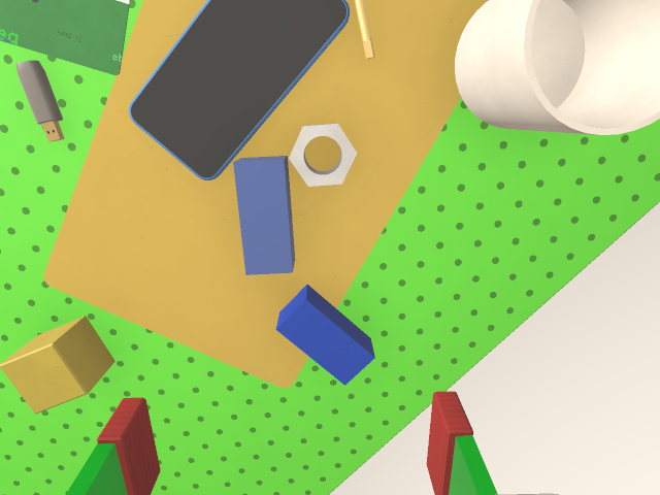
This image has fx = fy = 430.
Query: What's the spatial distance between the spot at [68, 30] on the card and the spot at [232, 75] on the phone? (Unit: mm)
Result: 106
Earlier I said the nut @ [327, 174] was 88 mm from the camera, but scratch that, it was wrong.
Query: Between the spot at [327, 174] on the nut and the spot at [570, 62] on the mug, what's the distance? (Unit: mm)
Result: 174
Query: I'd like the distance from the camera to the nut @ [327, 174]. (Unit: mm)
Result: 278
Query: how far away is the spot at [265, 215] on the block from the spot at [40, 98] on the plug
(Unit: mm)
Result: 160
